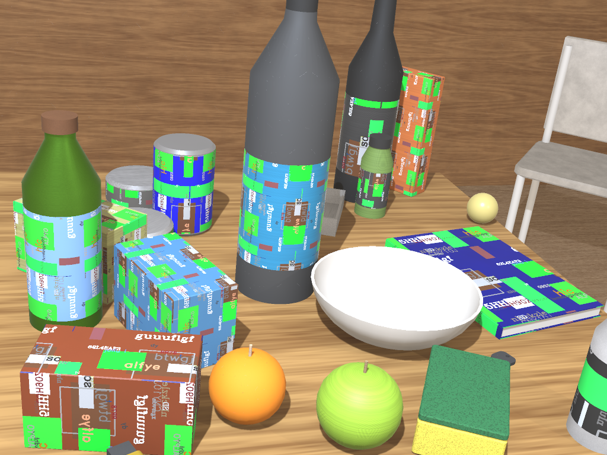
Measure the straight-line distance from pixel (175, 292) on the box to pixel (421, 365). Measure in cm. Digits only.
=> 24.5
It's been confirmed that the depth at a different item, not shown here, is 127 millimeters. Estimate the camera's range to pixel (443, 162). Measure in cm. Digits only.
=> 352.7
